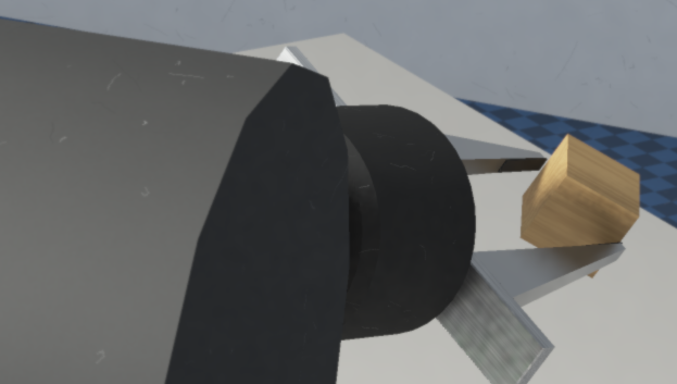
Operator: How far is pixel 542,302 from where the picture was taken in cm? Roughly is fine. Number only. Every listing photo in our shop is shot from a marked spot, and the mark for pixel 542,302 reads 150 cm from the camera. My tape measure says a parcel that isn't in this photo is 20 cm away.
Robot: 150
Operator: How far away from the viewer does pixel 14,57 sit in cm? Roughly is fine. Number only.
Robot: 48
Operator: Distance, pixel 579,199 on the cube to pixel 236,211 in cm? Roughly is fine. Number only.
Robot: 60
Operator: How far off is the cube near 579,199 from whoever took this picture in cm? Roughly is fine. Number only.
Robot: 106
